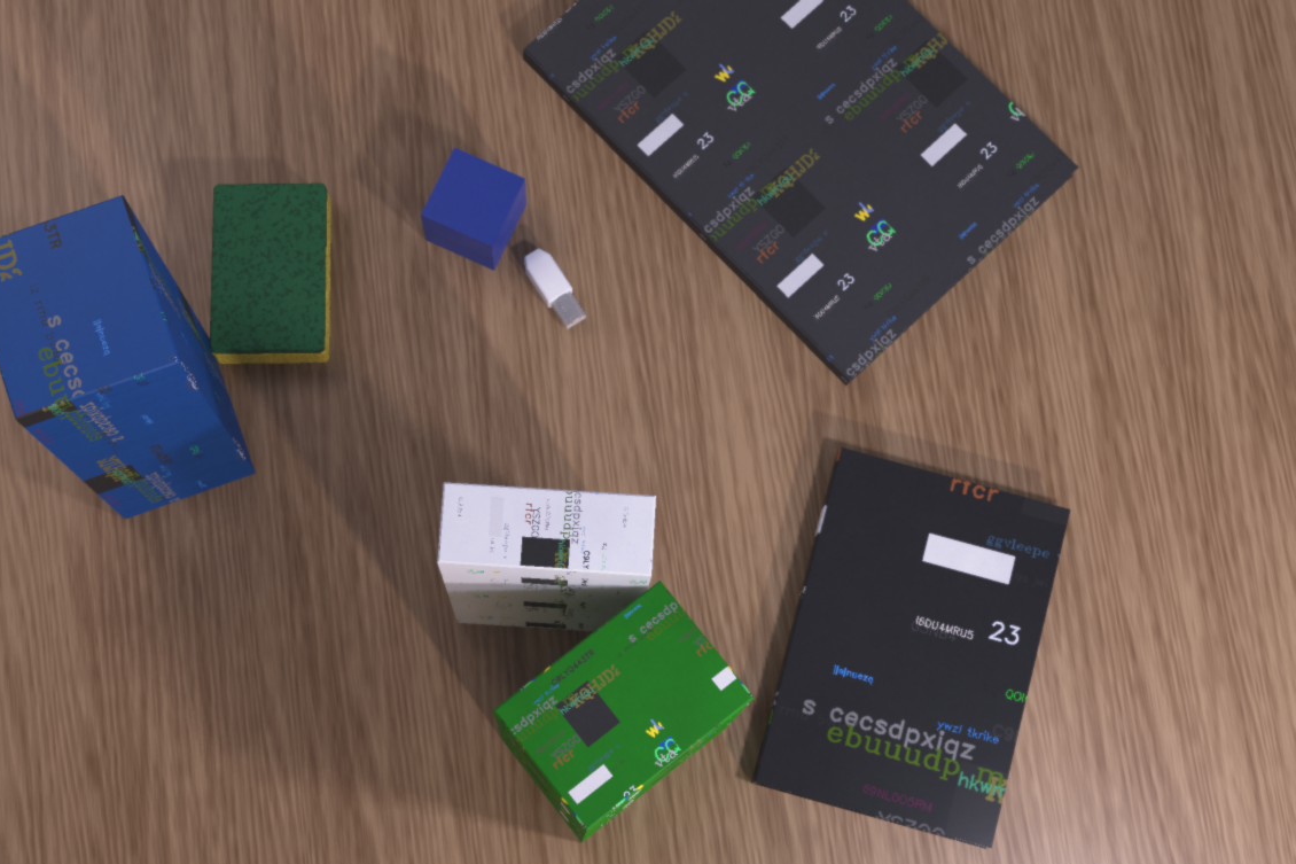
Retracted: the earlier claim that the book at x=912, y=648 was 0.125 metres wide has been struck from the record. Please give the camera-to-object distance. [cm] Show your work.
Actual size ≈ 12.1 cm
Edge pixels: (794, 617), (1030, 678)
Size in pixels = √((1030 - 794)² + (678 - 617)²) = 244 px
Focal length ≈ 2050 px
Distance from the camera = focal length × actual size / size in pixels = 2050 × 12.1 / 244 = 101.7 cm
